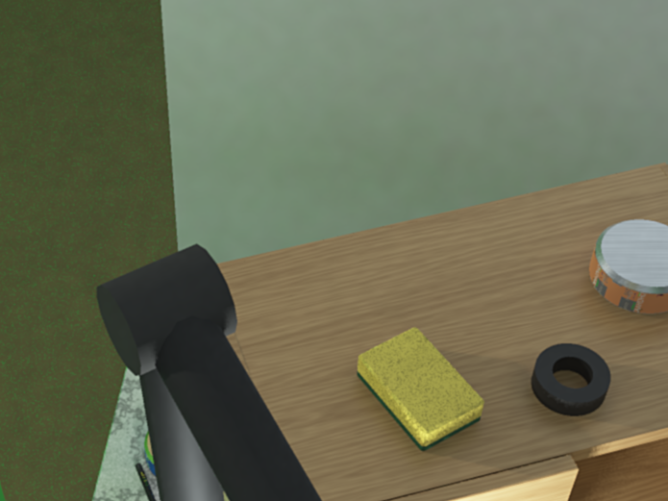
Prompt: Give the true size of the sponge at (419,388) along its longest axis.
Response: 9.4 centimeters

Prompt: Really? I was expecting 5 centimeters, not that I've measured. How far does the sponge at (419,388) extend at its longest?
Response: 9.4 centimeters

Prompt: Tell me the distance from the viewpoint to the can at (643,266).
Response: 106.6 centimeters

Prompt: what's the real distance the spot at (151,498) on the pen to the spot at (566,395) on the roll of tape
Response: 61 centimeters

